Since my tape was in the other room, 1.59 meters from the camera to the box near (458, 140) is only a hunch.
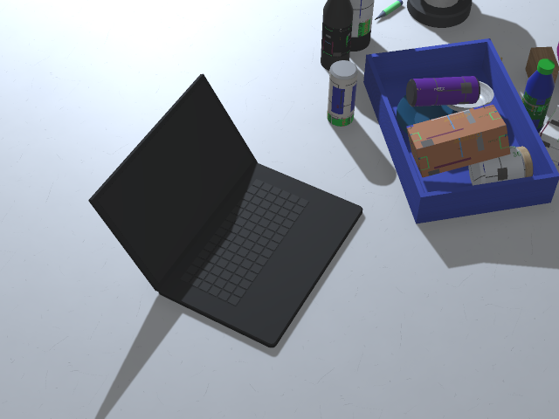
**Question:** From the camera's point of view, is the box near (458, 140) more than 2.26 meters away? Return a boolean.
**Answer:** False

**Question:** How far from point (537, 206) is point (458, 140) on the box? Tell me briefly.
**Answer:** About 0.21 meters apart.

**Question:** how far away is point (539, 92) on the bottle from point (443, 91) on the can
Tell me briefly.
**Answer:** Close to 0.18 meters.

